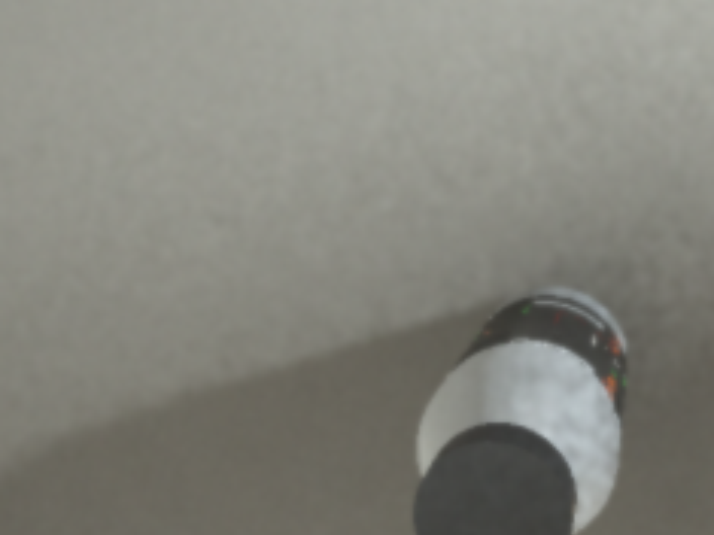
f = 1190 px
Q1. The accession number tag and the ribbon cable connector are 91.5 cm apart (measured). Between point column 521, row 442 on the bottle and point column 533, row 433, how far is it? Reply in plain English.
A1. About 0.8 cm, straight-line.

